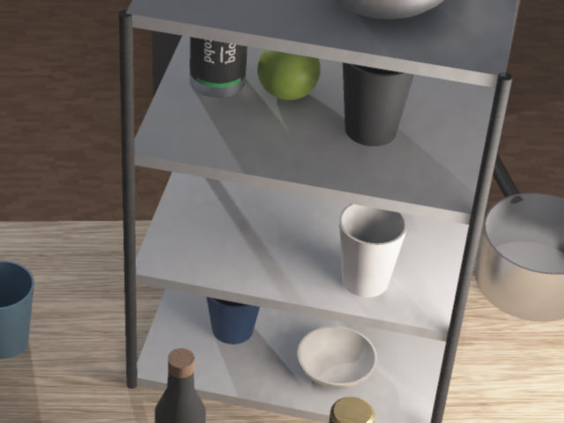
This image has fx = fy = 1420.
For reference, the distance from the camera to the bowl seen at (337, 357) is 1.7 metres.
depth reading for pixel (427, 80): 1.56 metres
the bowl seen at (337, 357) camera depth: 1.7 metres
